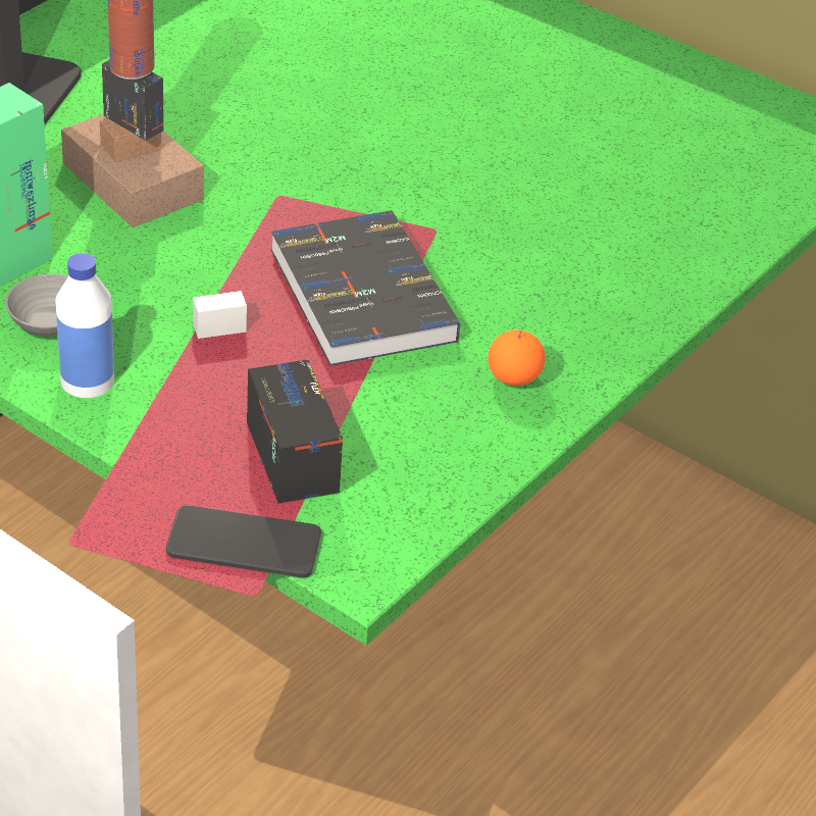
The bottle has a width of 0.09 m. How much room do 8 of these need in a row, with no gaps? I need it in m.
0.72 m
